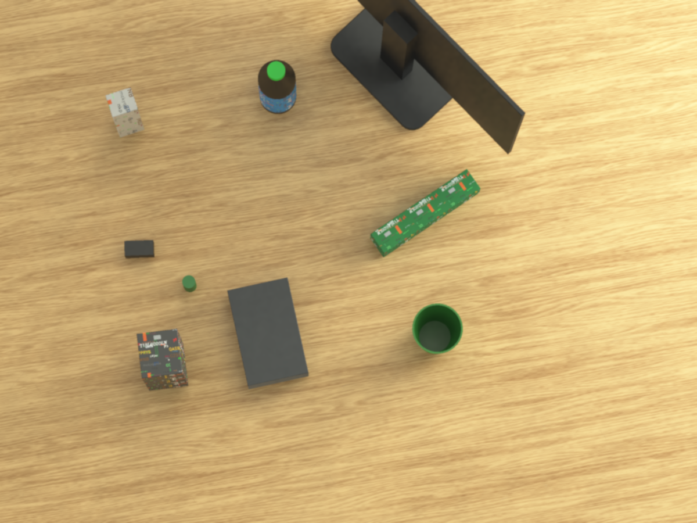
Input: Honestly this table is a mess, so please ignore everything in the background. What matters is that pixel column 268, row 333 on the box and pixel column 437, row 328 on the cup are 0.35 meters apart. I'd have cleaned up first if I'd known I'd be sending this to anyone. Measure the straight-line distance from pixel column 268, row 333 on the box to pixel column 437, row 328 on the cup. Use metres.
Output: 0.35 meters
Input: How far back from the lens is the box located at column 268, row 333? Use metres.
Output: Approximately 5.37 meters
